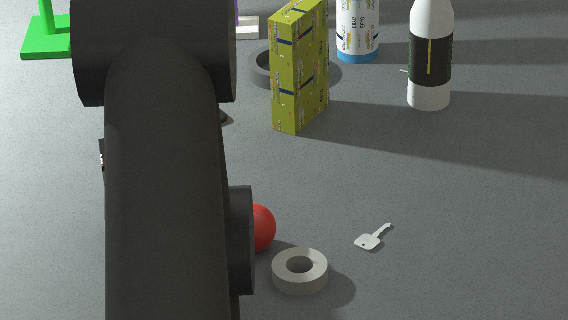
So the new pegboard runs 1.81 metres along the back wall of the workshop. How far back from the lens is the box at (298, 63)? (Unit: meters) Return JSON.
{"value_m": 1.53}
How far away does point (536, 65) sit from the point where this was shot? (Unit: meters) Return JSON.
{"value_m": 1.72}
